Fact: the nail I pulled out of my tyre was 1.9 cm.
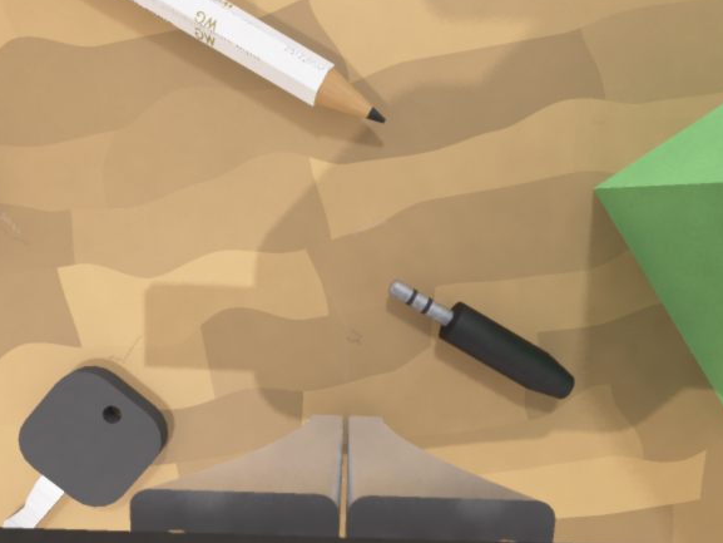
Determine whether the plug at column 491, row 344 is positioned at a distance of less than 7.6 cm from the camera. No
